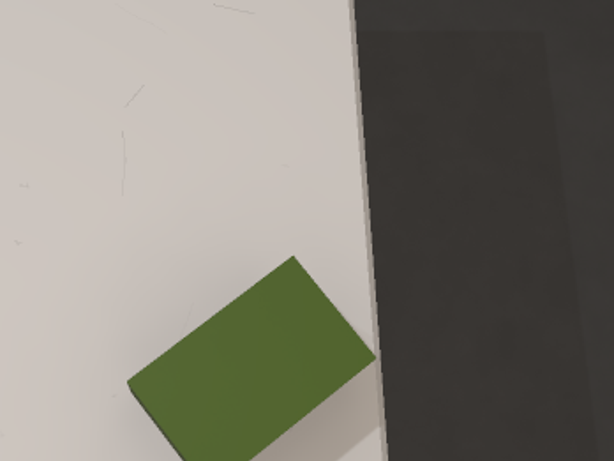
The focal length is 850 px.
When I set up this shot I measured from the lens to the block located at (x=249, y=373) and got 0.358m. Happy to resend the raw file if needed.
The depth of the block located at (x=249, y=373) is 0.358m.
